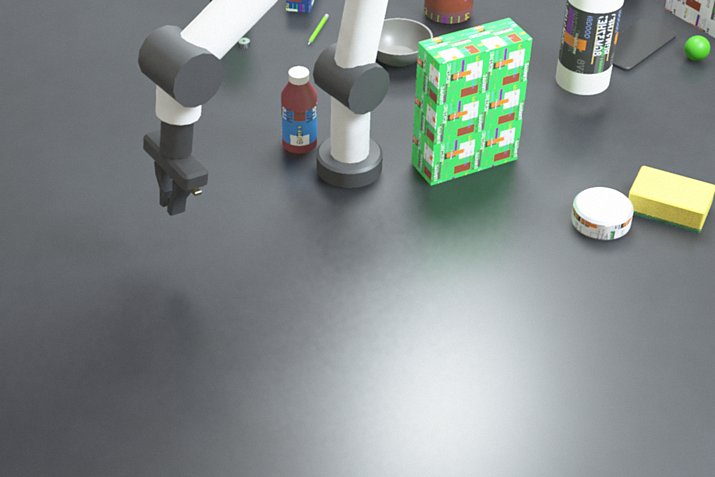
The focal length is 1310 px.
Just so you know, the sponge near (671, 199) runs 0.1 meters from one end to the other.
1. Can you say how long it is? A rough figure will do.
0.1 meters
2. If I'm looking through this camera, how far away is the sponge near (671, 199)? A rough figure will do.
1.7 meters
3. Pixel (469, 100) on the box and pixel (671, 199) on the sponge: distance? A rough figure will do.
0.3 meters
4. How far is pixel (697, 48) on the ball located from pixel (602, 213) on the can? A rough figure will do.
0.4 meters
